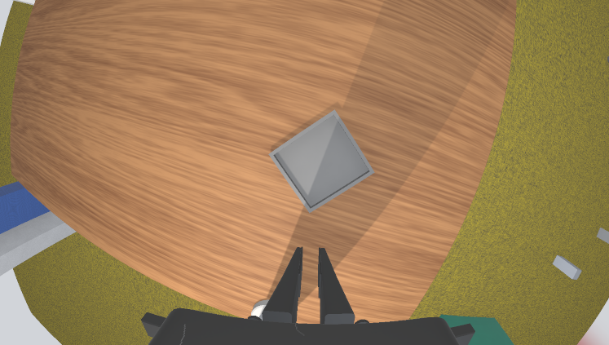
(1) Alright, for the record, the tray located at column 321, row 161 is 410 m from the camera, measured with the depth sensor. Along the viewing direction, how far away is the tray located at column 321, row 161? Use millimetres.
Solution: It looks closer to 414 mm, so I'd double-check that 410 m.
